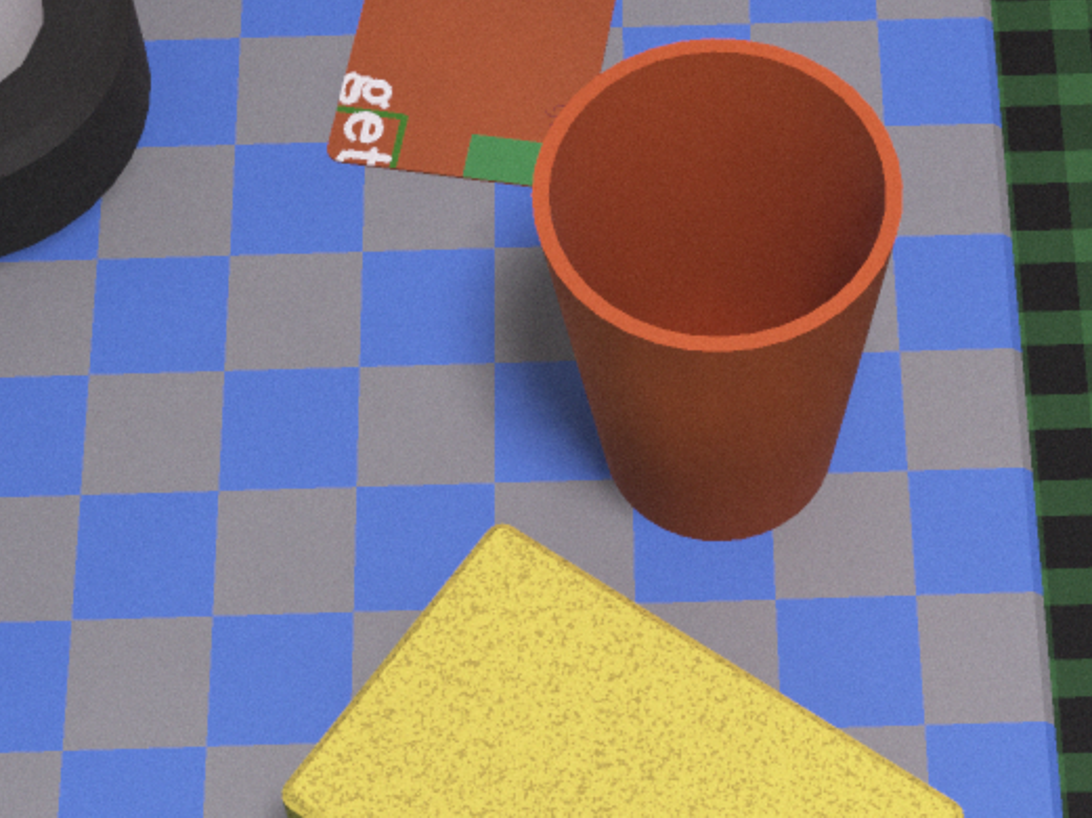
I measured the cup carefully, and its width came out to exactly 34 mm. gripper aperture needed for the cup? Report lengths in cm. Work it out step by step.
Actual span ~ 3.4 cm, as given
No estimate is needed, so the answer is 3.4 cm.
